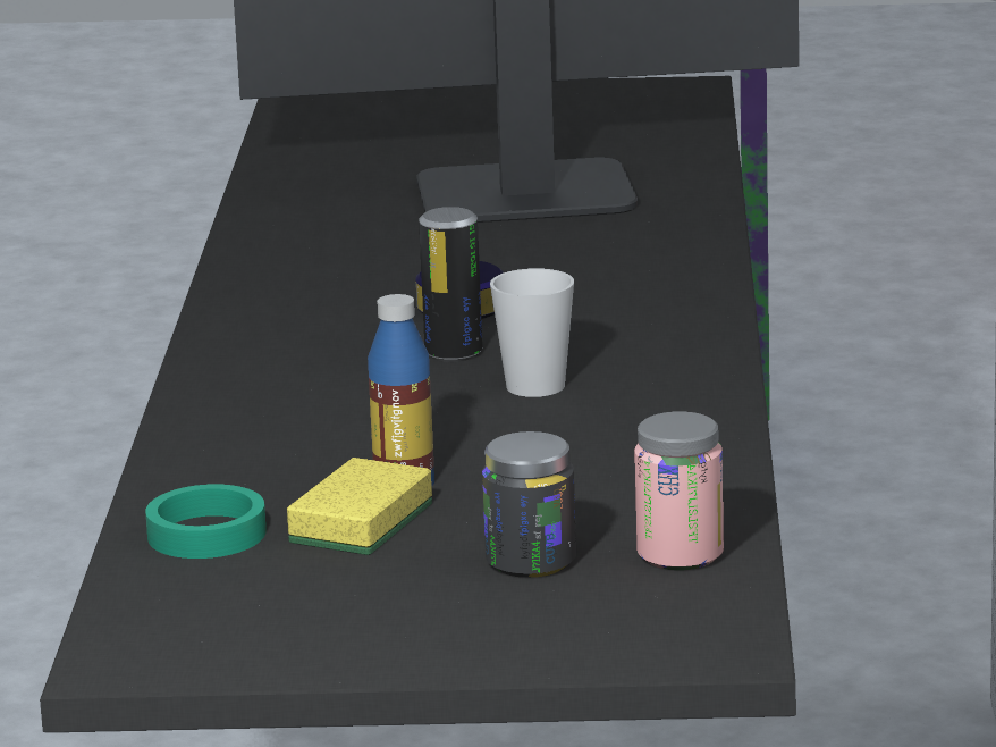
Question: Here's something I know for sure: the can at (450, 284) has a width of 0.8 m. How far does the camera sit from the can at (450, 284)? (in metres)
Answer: 3.07 m

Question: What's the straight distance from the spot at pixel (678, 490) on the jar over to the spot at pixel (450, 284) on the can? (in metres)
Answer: 0.52 m

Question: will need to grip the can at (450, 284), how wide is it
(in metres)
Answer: I think there's been a mix-up: it looks like 0.05 m, not 0.8 m.

